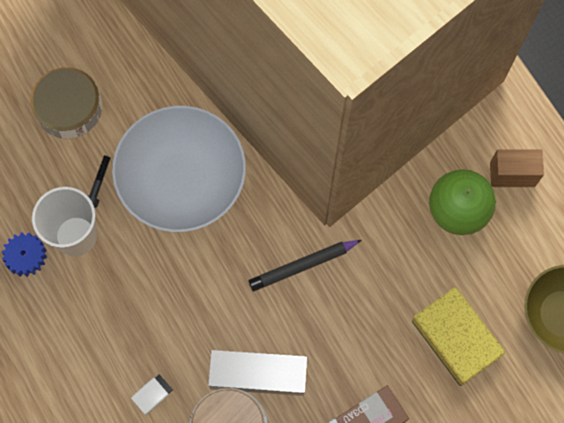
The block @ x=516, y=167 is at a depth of 1.343 m.
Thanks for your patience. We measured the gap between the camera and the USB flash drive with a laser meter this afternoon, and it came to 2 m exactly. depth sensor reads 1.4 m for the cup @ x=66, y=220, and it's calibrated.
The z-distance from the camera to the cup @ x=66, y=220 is 1.4 m.
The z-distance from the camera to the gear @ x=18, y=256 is 1.372 m.
